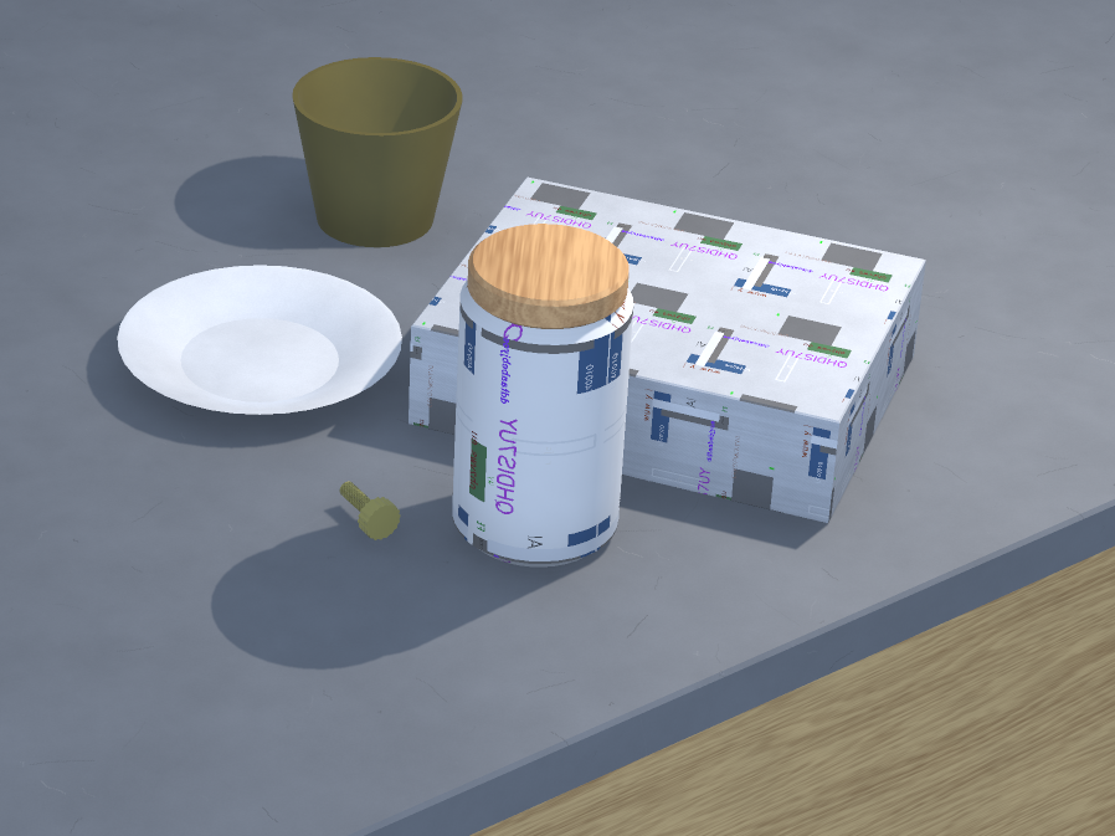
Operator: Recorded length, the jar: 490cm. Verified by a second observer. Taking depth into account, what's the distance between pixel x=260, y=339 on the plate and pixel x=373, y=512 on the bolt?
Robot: I get 18cm.
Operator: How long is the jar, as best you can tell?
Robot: 490cm can't be right. It looks like about 16cm.
